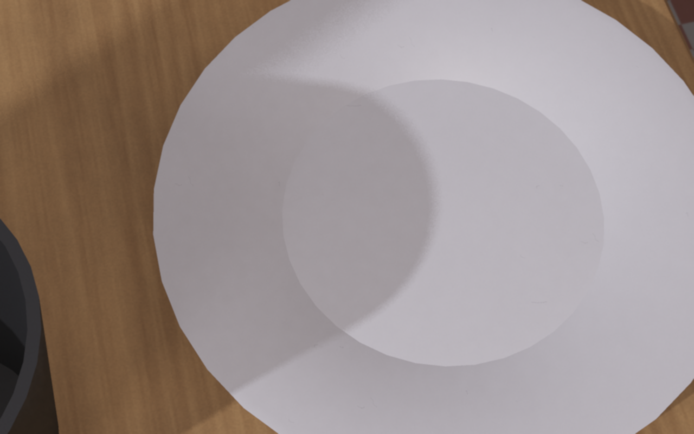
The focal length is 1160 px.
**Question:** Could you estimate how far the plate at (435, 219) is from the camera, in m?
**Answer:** 0.357 metres

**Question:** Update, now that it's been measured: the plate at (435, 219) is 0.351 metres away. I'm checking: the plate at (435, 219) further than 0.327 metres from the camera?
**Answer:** Yes

